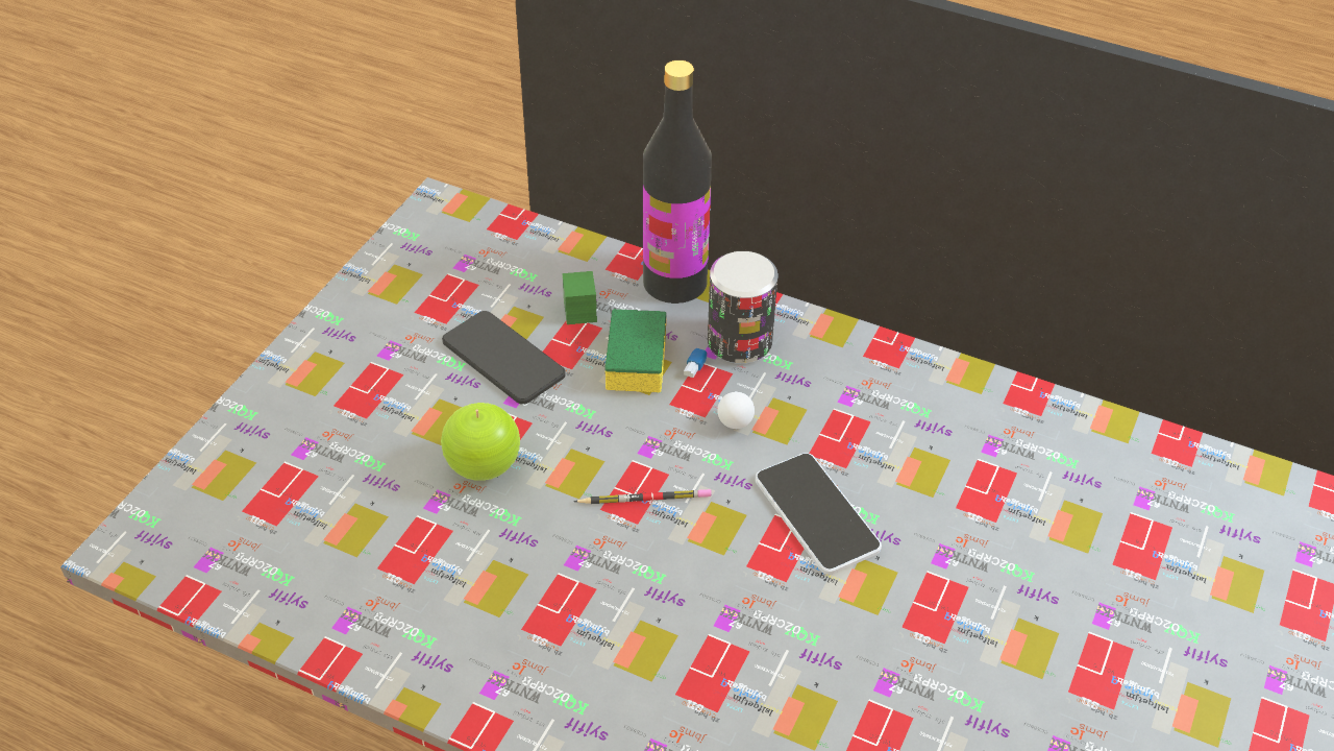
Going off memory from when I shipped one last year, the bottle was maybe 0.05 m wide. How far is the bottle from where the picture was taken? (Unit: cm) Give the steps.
Actual span ≈ 7.3 cm
Edges: (643, 182), (710, 182)
Span in pixels = 710 - 643 = 67 px
Focal length ≈ 1530 px
Distance = focal length · actual span / span in pixels = 1530 · 7.3 / 67 = 166.7 cm
